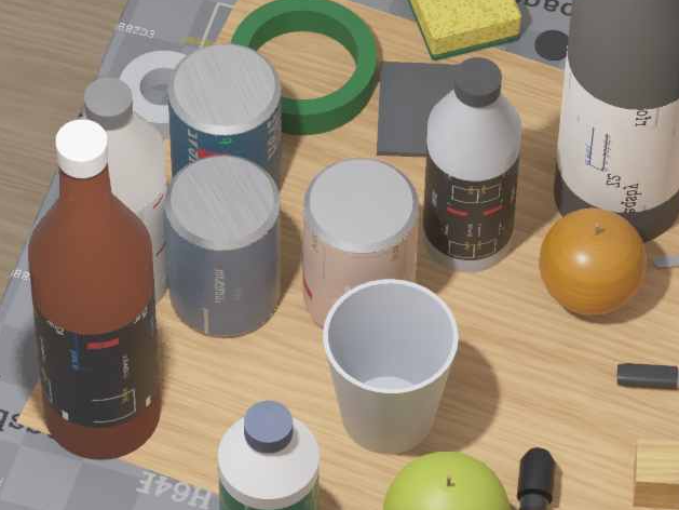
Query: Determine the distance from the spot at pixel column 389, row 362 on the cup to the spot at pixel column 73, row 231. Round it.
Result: ~0.3 m
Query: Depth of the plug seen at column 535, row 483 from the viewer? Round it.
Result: ~2.5 m
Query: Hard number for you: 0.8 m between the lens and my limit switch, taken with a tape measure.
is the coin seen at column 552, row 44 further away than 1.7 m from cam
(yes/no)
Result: yes
